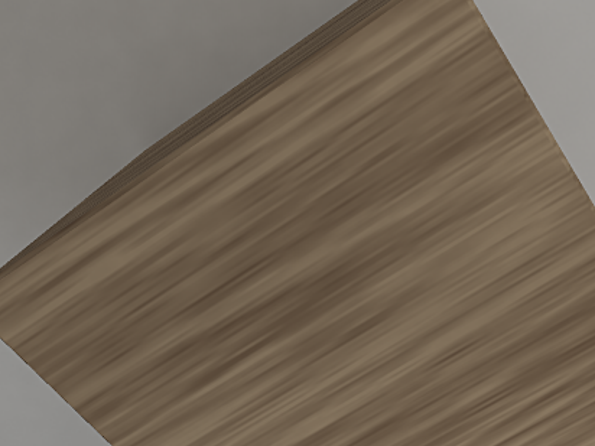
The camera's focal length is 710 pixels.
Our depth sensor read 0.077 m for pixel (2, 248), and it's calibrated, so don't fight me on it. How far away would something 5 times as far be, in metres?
It works out to 0.385 m.

